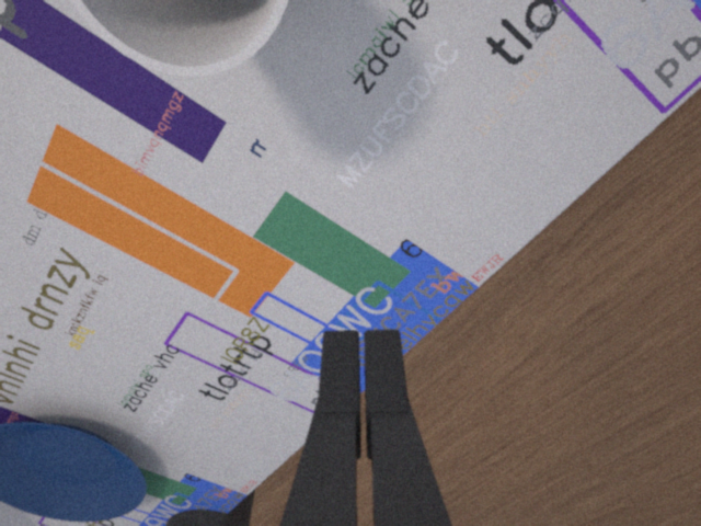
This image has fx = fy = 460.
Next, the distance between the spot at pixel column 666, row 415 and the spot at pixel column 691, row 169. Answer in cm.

89

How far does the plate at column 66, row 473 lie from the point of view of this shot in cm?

44

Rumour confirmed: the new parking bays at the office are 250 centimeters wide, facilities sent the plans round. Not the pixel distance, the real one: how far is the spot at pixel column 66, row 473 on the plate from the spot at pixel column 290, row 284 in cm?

32

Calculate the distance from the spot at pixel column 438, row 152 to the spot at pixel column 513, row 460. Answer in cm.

164

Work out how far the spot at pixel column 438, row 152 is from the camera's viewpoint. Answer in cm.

26.9

